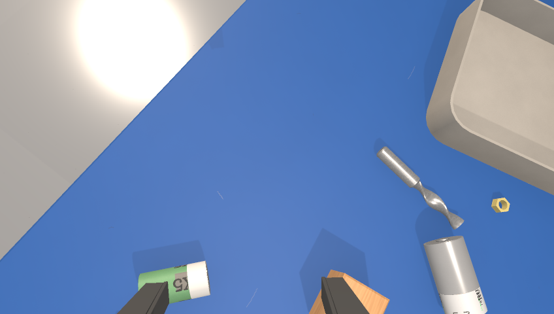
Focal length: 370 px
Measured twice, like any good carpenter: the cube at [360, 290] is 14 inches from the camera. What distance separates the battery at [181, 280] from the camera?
roughly 13.8 inches

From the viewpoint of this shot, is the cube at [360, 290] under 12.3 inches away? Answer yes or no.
no

